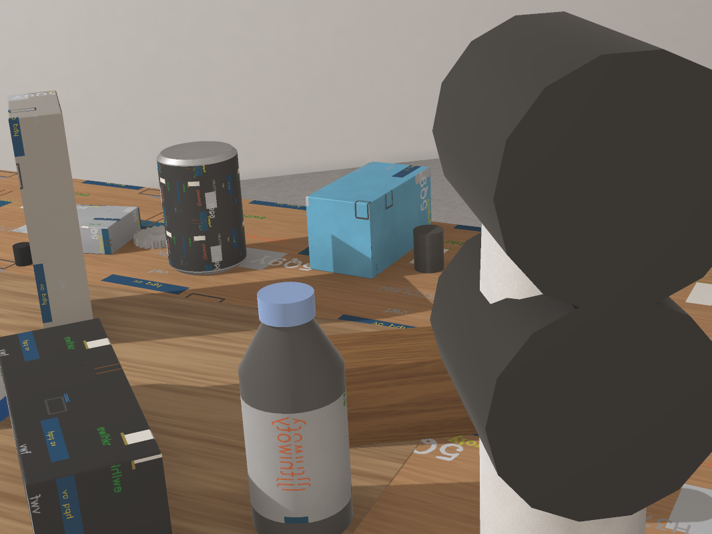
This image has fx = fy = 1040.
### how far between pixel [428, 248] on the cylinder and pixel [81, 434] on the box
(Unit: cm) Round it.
45

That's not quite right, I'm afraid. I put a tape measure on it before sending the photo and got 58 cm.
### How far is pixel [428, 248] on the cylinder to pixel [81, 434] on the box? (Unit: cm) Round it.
58

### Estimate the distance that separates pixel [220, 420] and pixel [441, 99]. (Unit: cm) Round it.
46

